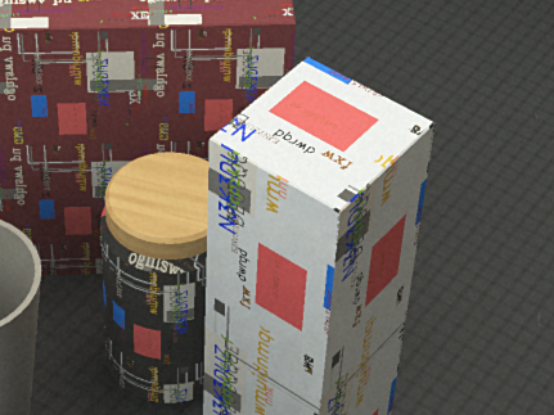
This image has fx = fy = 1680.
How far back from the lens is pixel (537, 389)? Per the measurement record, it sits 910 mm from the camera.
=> The depth is 910 mm.
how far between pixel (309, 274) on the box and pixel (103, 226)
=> 139 mm
